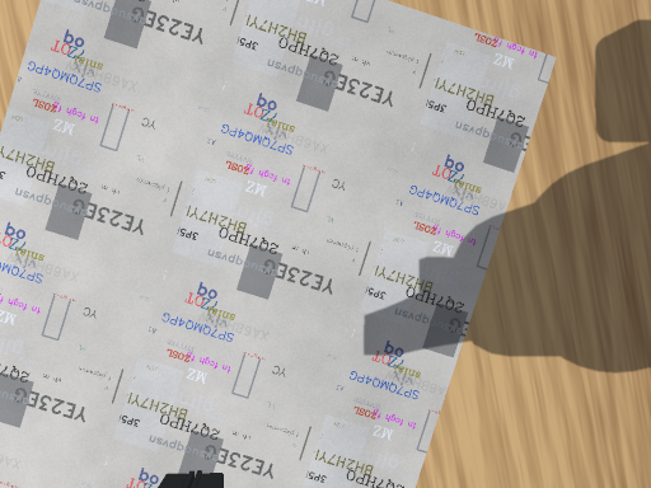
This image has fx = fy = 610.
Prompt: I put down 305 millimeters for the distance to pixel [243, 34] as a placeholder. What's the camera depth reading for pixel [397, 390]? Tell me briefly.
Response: 261 millimeters or so.

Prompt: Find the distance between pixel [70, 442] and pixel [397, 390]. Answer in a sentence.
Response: They're about 140 millimeters apart.

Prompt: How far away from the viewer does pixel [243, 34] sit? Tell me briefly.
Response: Maybe 253 millimeters.

